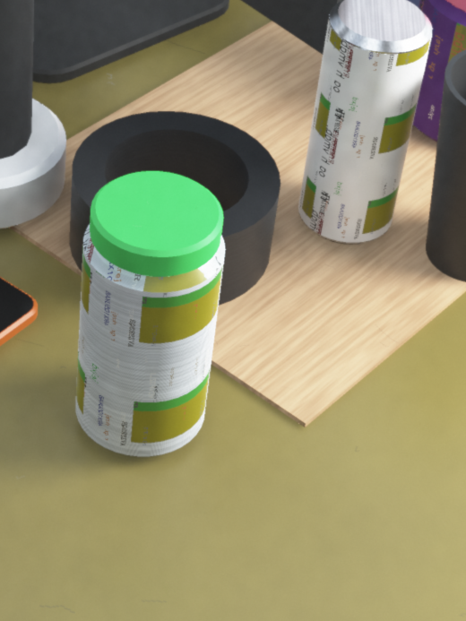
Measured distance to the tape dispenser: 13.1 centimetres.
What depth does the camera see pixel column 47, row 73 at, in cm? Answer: 96.3 centimetres.
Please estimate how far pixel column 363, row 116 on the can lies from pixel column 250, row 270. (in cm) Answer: 9.9 centimetres.
